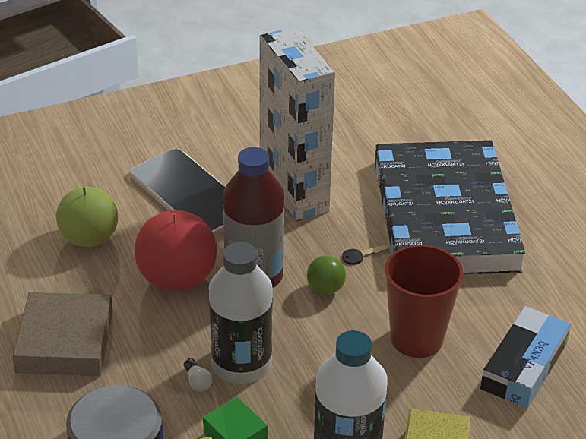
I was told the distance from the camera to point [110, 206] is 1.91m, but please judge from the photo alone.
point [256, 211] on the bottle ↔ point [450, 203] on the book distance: 0.25m
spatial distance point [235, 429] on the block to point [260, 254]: 0.21m
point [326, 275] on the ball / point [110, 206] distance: 0.24m
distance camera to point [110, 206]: 1.44m
